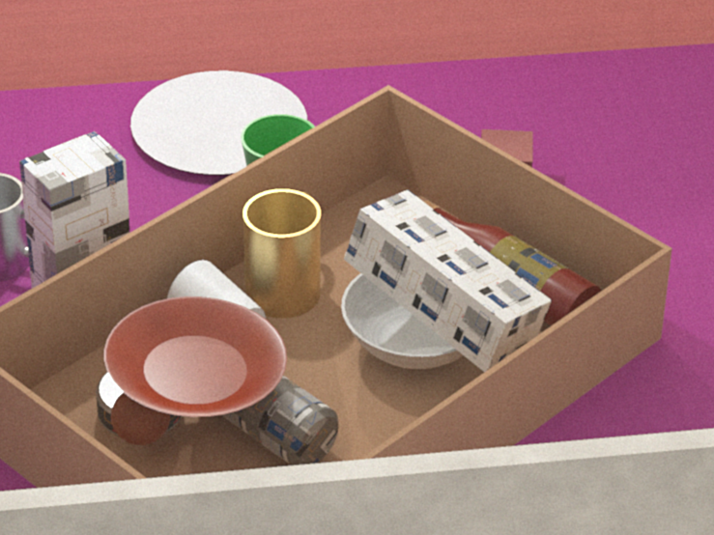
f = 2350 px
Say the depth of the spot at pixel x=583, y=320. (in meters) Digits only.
2.3
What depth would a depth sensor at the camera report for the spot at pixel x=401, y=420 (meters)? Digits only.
2.34
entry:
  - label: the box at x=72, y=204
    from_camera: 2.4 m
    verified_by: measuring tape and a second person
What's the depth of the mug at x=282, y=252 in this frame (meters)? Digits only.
2.43
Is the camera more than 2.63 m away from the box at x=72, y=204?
No
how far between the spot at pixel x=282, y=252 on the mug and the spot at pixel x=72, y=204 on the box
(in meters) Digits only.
0.22
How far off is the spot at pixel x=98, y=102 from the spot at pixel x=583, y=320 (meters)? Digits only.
0.75
